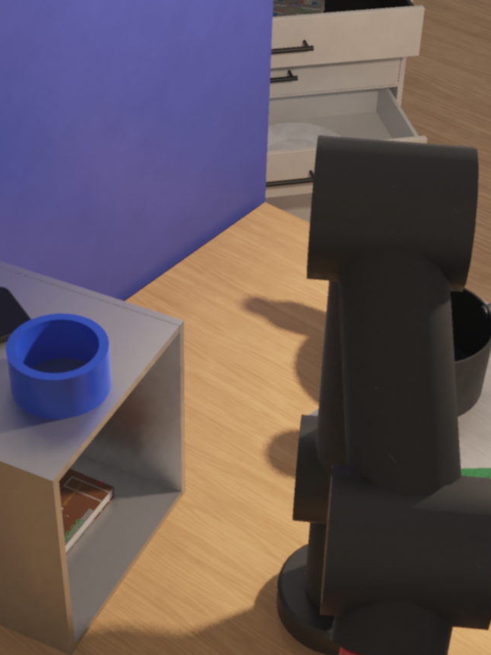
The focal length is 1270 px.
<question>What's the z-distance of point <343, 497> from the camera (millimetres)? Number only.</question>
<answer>811</answer>
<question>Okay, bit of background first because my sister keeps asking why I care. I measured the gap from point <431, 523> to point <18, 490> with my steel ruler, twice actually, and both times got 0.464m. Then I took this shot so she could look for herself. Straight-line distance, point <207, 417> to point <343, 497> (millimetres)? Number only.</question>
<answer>729</answer>
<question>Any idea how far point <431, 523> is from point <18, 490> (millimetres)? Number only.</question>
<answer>464</answer>
